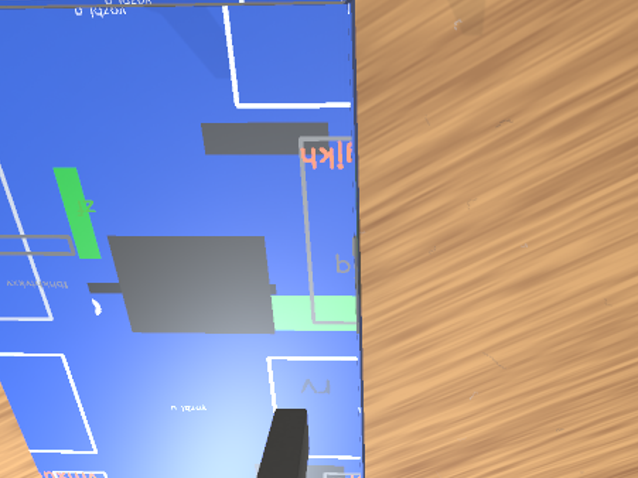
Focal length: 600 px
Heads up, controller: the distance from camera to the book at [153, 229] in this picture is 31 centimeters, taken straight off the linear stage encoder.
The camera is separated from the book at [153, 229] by 31 centimeters.
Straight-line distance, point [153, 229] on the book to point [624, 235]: 25.2 centimeters.
